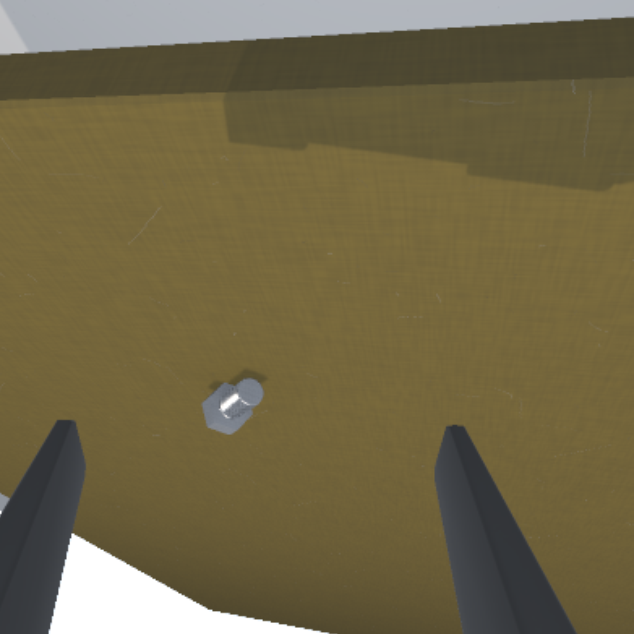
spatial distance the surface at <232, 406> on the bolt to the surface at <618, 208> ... 22.6 cm
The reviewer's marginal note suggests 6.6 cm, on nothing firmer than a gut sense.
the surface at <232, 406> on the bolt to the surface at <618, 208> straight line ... 22.6 cm
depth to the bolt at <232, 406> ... 36.2 cm
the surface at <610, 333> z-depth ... 27.2 cm
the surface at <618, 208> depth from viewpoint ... 20.9 cm
